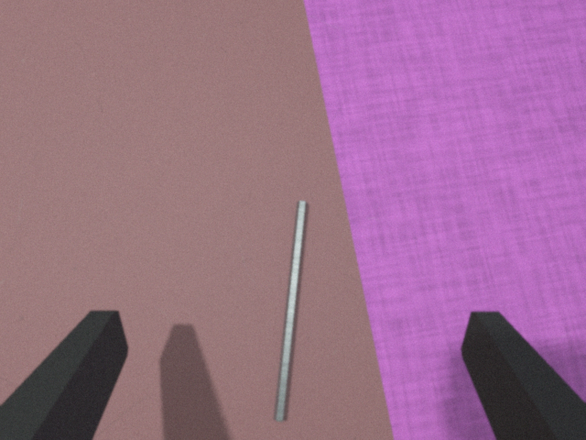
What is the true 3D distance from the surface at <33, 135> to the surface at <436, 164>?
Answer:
Roughly 0.14 metres
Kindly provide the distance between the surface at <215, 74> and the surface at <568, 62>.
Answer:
Roughly 0.135 metres
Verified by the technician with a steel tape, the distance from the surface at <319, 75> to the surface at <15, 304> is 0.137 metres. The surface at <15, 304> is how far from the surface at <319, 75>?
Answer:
0.137 metres
